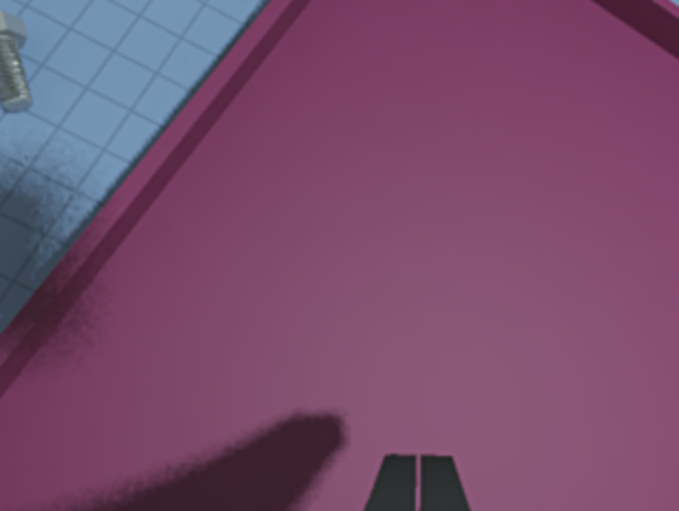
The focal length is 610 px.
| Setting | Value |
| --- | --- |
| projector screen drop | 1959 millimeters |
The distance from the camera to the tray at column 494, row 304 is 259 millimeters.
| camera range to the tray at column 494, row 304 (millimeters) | 259 |
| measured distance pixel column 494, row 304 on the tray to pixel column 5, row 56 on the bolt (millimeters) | 218 |
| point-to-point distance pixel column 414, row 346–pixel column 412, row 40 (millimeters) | 139 |
